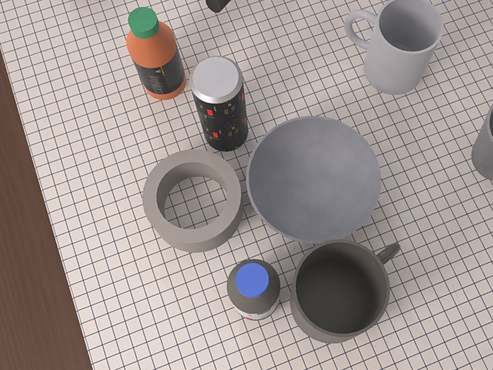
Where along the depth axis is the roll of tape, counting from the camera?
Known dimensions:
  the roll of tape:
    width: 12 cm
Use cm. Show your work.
Actual size ≈ 12.0 cm, as given
Edges: (155, 230), (233, 171)
Apparent size = √((233 − 155)² + (230 − 171)²) = 98 px
Focal length ≈ 570 px
Distance from the camera = focal length × actual size / apparent size = 570 × 12.0 / 98 = 69.8 cm
